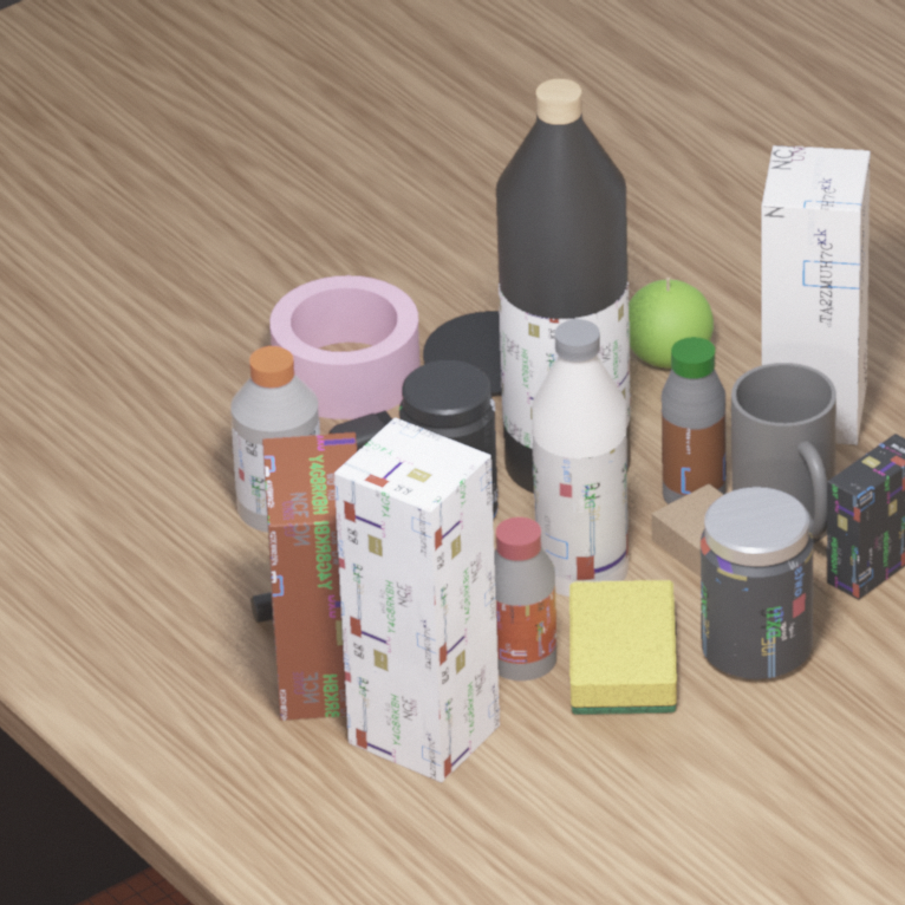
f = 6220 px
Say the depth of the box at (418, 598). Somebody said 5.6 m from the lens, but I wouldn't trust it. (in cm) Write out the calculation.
Physical size ≈ 10.0 cm
Endpoints: (341, 602), (494, 597)
Size in the image = √((494 − 341)² + (602 − 597)²) = 153 px
Distance = focal length × physical size / size in the image = 6220 × 10.0 / 153 = 406.5 cm
